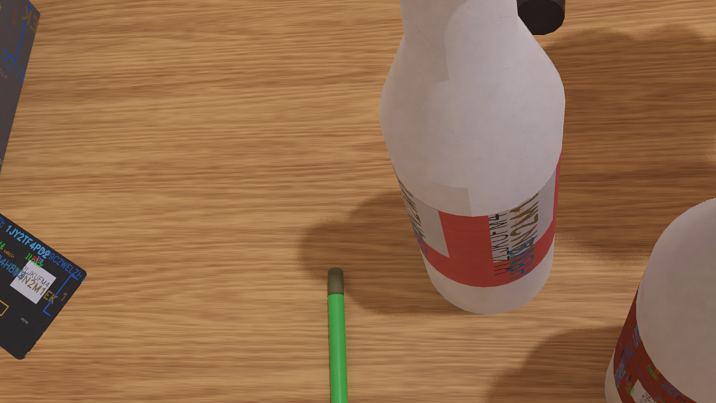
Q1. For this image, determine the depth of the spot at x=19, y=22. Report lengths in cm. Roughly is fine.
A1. I'd say 48 cm.

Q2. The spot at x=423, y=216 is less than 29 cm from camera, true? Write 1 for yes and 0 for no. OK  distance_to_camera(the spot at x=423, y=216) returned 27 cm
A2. 1

